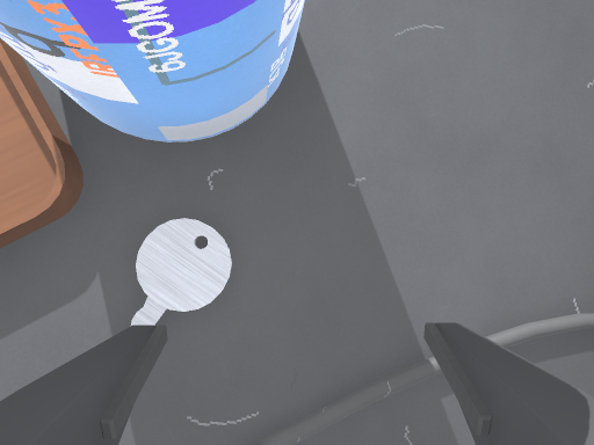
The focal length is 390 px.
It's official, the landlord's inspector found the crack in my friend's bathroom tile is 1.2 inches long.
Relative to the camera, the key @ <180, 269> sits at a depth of 4.6 inches.
